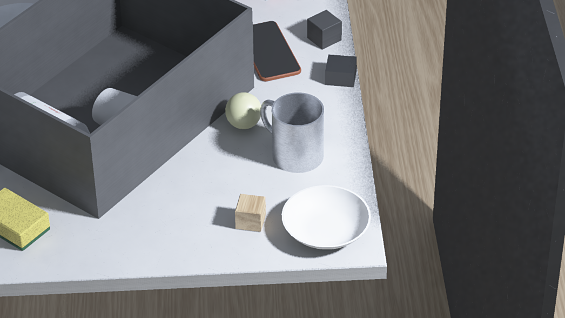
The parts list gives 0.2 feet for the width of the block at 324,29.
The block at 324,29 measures 0.2 feet across.
